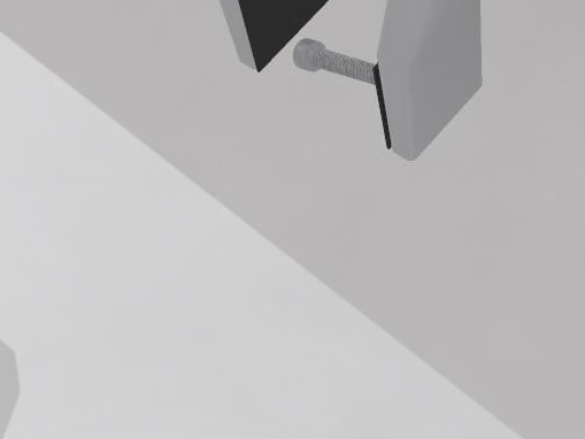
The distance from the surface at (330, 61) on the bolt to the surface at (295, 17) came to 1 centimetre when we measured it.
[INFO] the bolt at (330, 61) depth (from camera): 33 centimetres
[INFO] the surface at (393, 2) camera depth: 27 centimetres
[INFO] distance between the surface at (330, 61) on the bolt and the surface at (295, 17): 1 centimetre
